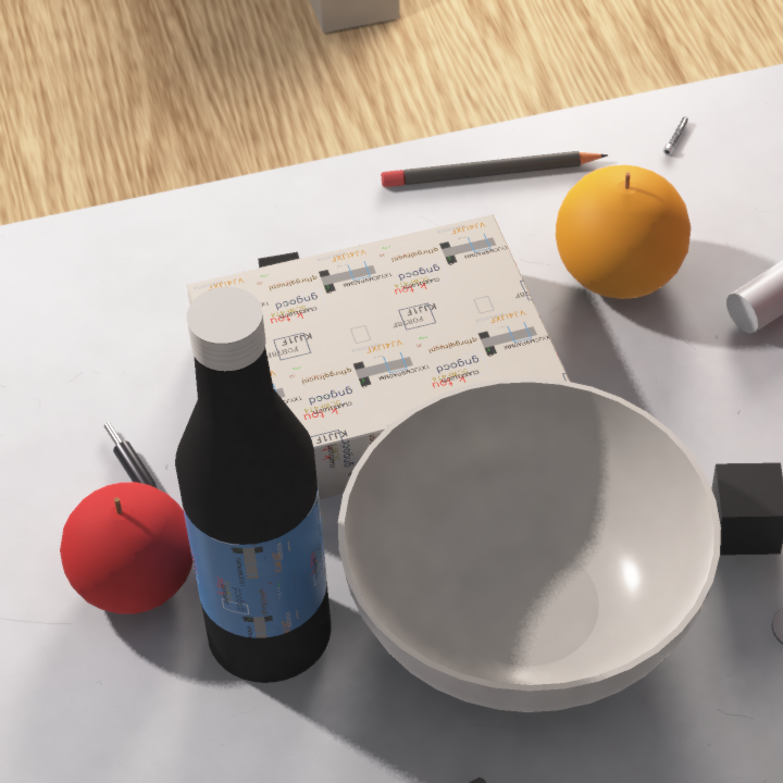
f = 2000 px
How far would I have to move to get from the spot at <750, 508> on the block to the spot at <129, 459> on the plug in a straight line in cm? 31.7 cm
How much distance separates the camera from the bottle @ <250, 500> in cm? 84.2 cm
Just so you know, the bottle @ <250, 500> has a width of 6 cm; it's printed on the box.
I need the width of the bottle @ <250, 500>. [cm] 6 cm
